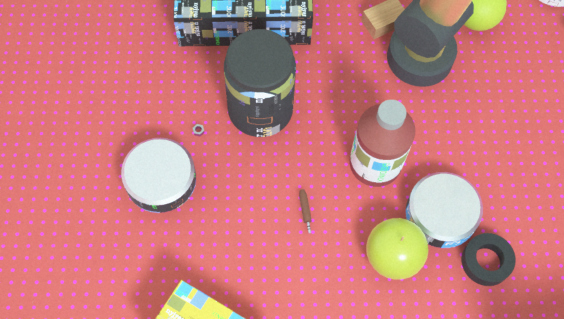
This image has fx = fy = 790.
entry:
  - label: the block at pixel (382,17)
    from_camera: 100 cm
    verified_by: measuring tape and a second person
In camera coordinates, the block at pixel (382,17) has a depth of 100 cm.
